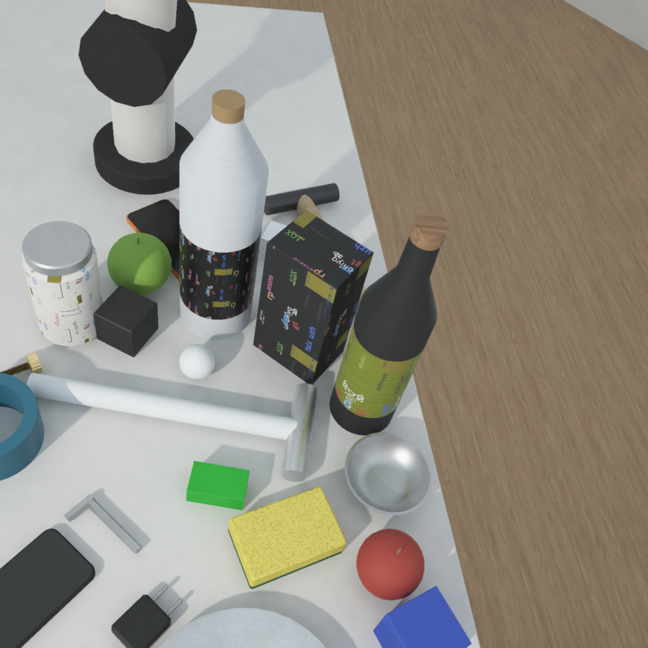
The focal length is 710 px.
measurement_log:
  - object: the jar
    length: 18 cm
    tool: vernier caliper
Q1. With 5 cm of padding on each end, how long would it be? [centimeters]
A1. That would be 28 cm.

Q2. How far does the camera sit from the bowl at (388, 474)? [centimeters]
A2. 96.4 cm from the camera.

